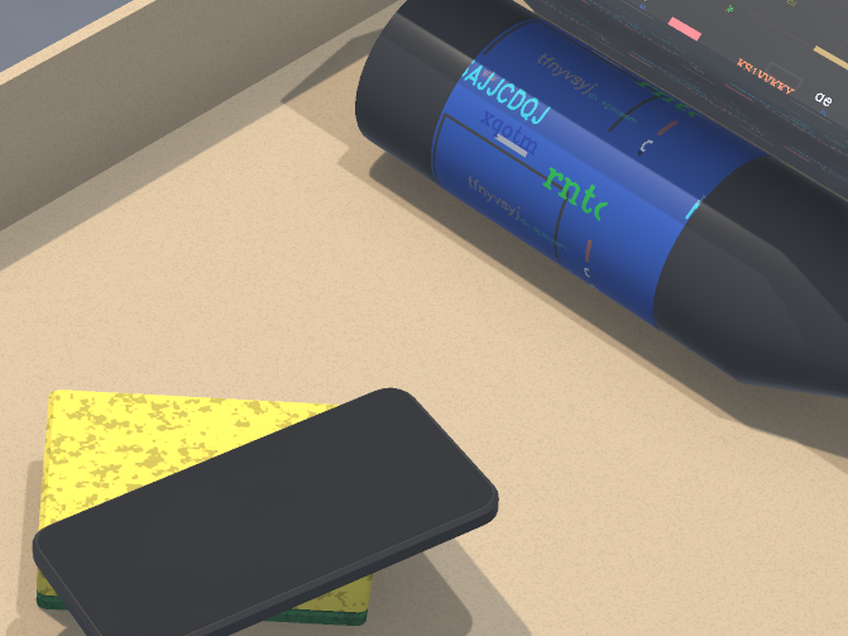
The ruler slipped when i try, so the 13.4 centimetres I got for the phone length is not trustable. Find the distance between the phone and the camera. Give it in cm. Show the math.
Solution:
Actual size ≈ 14.6 cm
Edge pixels: (69, 610), (457, 443)
Size in the image = √((457 − 69)² + (610 − 443)²) = 422 px
Focal length ≈ 3010 px
Distance = focal length × actual size ÷ size in the image = 3010 × 14.6 ÷ 422 = 104.1 cm
